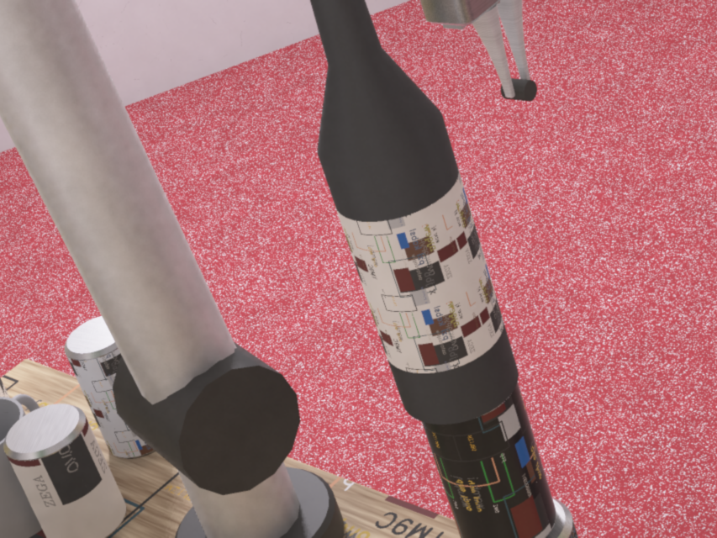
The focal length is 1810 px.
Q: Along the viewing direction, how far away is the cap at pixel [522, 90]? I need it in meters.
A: About 1.48 meters.
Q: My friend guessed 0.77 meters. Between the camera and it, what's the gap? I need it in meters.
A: About 1.48 meters.
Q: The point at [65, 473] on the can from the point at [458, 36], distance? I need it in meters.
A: About 2.83 meters.
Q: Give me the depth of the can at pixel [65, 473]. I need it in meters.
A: About 1.52 meters.
